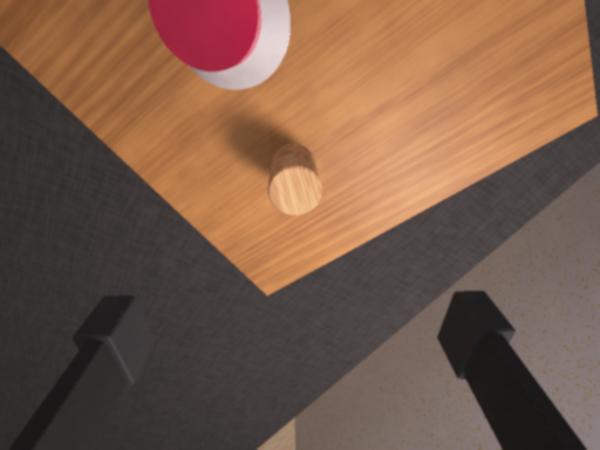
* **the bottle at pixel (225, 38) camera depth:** 0.084m.
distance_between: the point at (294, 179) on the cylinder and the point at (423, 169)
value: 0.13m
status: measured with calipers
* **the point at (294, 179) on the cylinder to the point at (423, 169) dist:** 0.13m.
